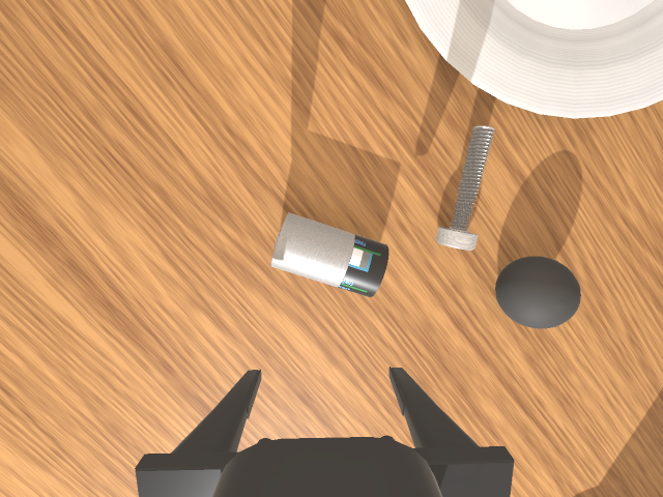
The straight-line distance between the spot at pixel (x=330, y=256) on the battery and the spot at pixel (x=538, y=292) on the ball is 4 inches.
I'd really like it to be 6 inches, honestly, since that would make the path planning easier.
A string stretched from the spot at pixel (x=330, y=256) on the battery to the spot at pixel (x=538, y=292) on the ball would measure 4 inches.
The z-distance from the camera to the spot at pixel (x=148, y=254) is 8 inches.
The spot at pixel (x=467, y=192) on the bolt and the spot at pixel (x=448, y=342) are 4 inches apart.
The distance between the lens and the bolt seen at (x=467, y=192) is 7 inches.
